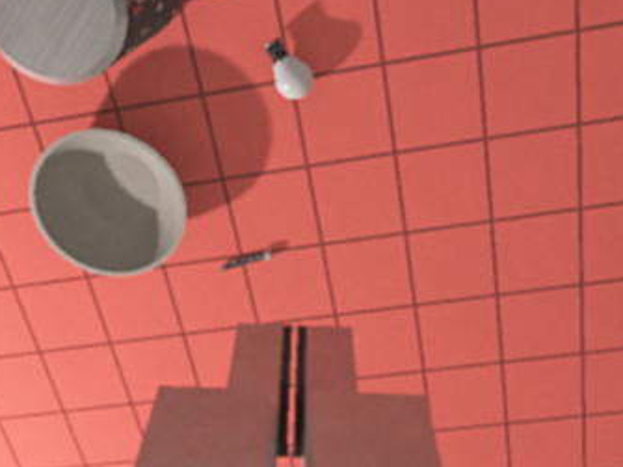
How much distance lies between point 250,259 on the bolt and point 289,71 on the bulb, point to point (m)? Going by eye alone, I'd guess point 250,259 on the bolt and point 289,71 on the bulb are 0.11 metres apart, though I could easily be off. About 0.13 metres.
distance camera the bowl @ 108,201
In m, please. About 0.47 metres.
